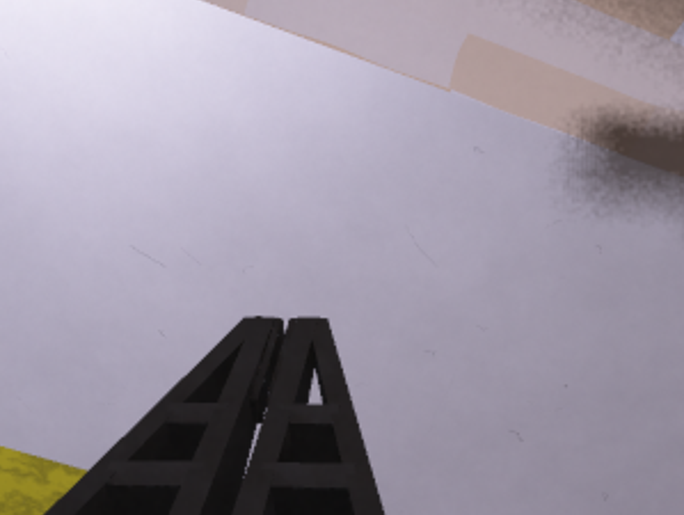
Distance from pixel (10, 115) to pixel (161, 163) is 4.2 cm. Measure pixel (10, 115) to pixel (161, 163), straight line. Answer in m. 0.042 meters
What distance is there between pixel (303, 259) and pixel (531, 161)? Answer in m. 0.078 meters
